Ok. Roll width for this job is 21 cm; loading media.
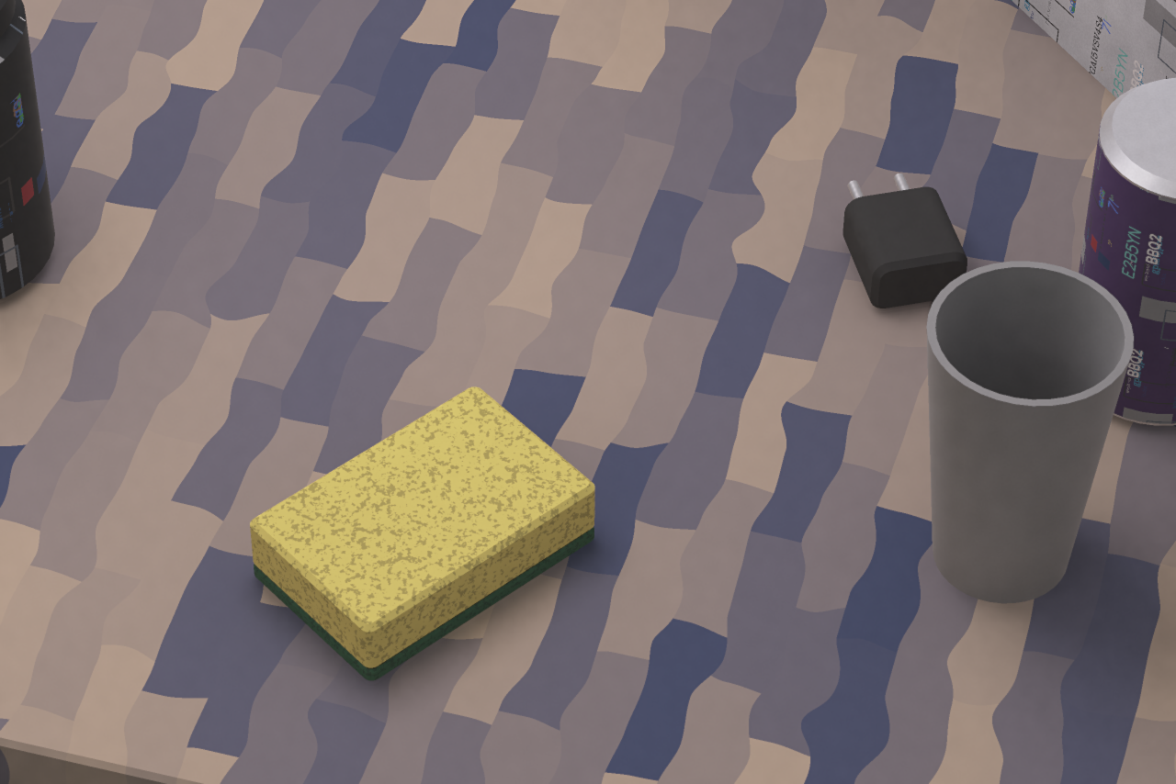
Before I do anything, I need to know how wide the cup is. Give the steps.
Distance ≈ 123.9 cm
Opposite edges: (930, 431), (1107, 431)
Apparent size = 1107 - 930 = 177 px
Focal length ≈ 3600 px
Real size = distance * apparent size / focal length = 123.9 * 177 / 3600 = 6.1 cm
